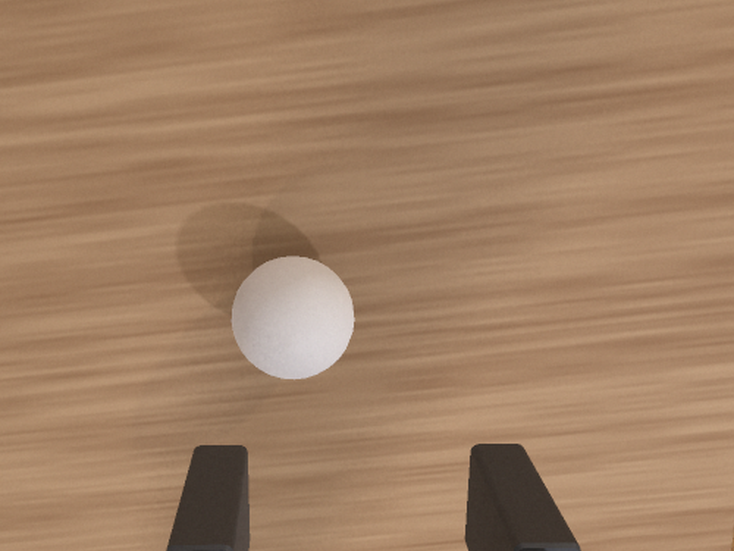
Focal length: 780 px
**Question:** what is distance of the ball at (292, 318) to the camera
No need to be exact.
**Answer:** 23 cm

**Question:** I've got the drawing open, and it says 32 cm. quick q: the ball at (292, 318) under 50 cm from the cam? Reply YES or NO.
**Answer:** YES

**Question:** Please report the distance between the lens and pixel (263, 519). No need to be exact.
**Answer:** 43 cm

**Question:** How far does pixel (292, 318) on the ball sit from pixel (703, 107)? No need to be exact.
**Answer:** 20 cm

